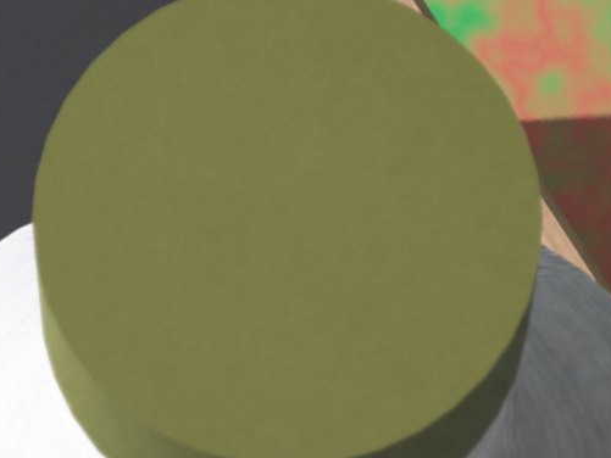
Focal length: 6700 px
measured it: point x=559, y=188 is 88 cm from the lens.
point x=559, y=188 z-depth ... 88 cm.
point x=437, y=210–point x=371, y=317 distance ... 0.9 cm.
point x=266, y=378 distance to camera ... 48.5 cm.
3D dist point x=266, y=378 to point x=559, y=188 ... 39.7 cm.
